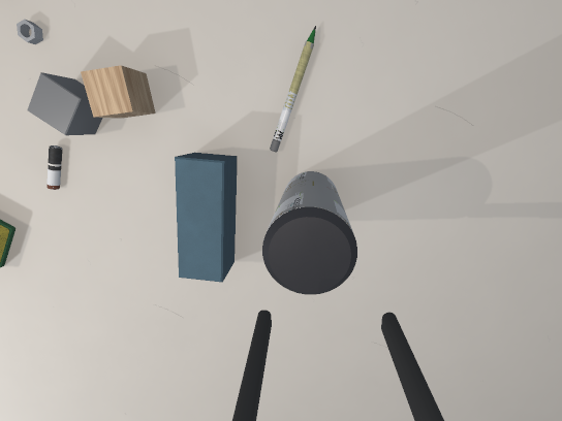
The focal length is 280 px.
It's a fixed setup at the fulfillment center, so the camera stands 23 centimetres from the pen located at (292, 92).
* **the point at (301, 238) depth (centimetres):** 14
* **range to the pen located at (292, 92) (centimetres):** 23
